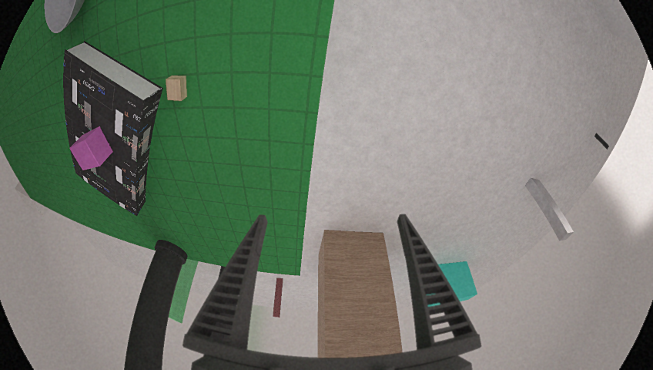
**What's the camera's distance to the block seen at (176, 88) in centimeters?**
Estimated at 16.2 cm.

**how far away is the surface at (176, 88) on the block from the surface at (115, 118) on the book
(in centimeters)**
I get 9.3 cm.

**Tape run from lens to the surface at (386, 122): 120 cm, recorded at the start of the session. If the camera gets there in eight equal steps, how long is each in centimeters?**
Going by the figure you gave, it's 15 cm.

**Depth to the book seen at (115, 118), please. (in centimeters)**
That's 16.7 cm.

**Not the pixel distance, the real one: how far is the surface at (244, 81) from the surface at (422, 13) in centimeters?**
It comes to 107.6 cm.

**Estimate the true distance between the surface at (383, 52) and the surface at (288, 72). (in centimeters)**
I get 96.6 cm.

